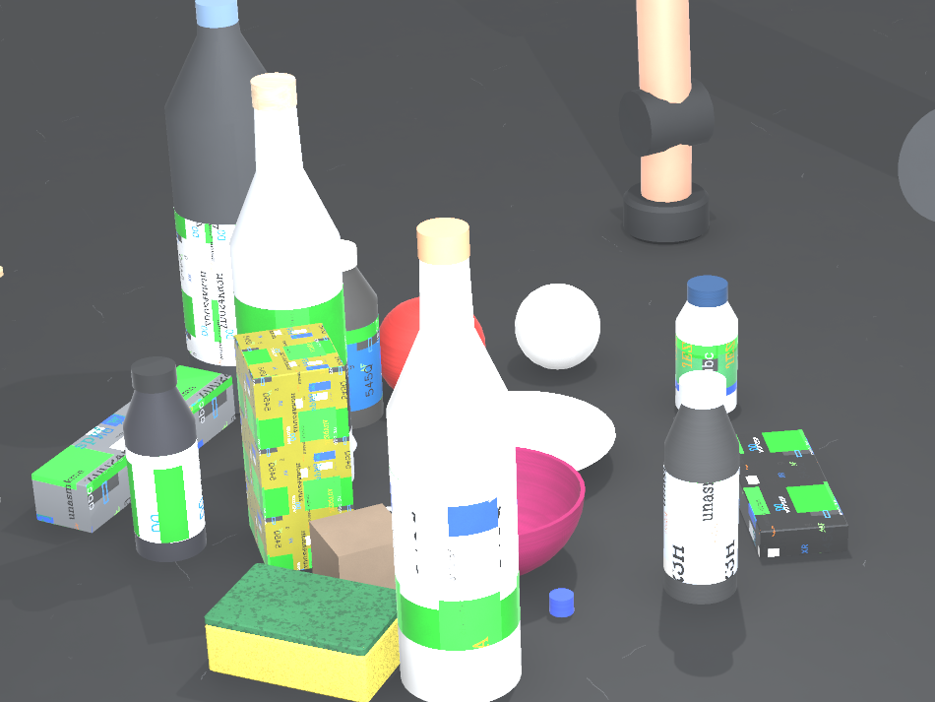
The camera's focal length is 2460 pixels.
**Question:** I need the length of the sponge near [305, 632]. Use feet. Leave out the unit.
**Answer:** 0.4

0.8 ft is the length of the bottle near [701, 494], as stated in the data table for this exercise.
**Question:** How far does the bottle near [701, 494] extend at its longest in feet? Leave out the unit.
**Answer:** 0.8

